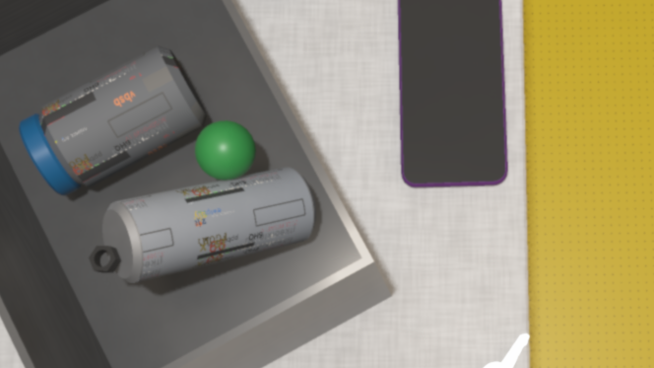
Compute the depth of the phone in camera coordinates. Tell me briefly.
Somewhere near 0.876 meters.
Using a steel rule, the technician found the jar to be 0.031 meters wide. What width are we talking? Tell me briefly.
0.031 meters, as you mentioned.
